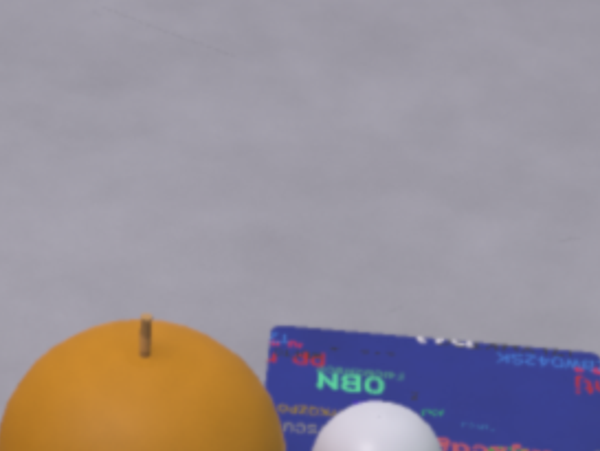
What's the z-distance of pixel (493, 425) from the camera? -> 59.7 cm
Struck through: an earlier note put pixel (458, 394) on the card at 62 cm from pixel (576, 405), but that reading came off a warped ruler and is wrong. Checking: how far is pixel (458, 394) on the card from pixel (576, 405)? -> 3 cm
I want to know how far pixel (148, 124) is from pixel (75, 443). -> 21.9 cm
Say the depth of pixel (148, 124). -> 70.6 cm
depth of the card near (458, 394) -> 60.7 cm
